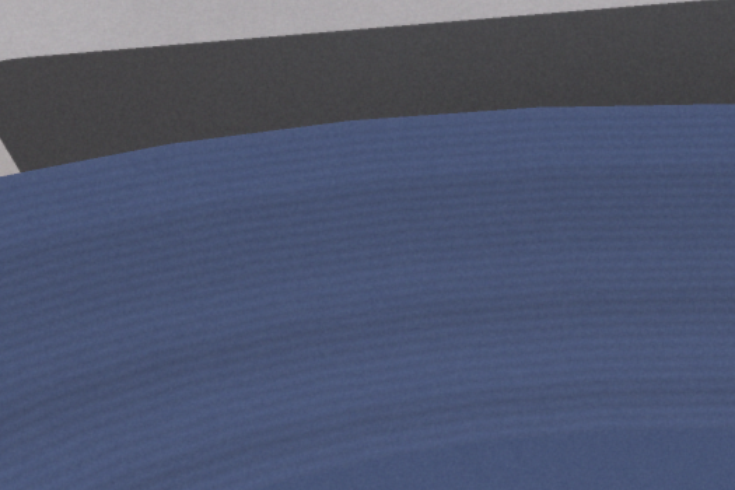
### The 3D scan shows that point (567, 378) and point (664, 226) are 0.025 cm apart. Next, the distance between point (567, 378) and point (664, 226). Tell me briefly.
It looks closer to 0.025 meters, so I'd double-check that 0.025 cm.

